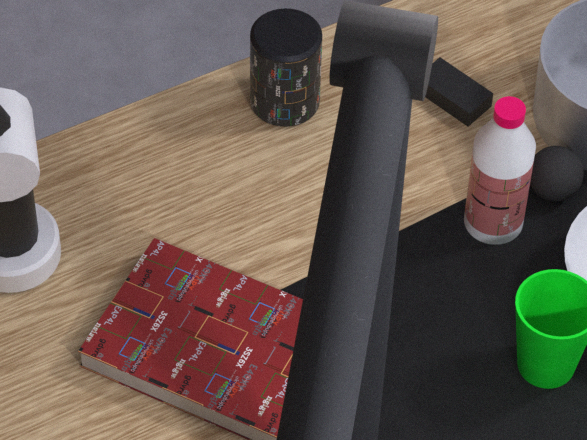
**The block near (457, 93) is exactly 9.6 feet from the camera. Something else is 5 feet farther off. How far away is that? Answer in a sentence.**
It works out to 14.6 feet.

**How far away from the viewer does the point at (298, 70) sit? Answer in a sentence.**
The distance from the camera to the point at (298, 70) is 9.3 feet.

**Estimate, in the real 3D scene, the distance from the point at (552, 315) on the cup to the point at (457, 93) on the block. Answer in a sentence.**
The straight-line distance between the point at (552, 315) on the cup and the point at (457, 93) on the block is 1.3 feet.

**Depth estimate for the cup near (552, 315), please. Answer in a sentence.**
The depth of the cup near (552, 315) is 8.8 feet.

